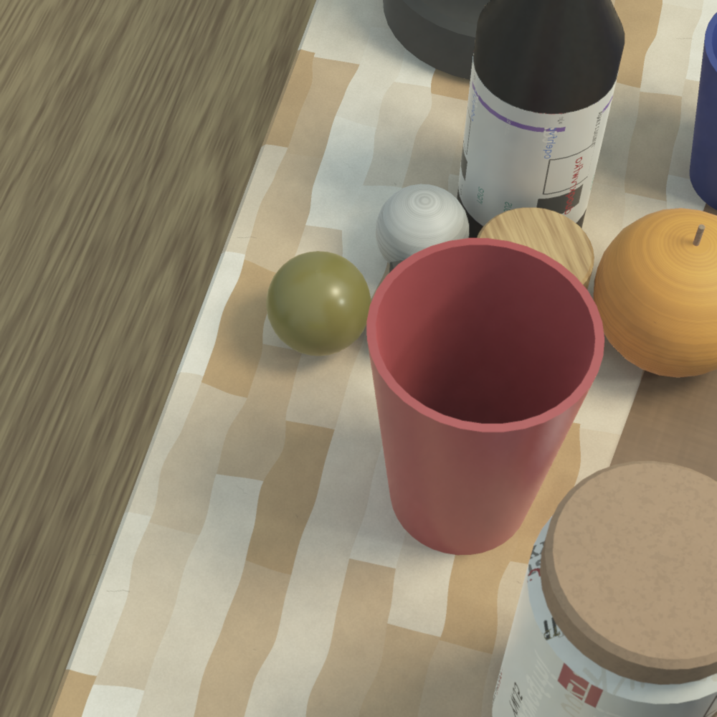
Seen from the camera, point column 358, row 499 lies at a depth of 21.8 inches.
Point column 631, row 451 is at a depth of 22.4 inches.
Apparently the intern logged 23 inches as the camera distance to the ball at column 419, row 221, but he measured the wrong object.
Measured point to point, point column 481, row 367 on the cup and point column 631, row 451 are 3.1 inches apart.
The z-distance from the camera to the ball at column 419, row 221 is 23.1 inches.
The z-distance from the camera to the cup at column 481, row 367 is 21.1 inches.
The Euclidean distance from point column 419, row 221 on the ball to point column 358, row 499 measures 4.7 inches.
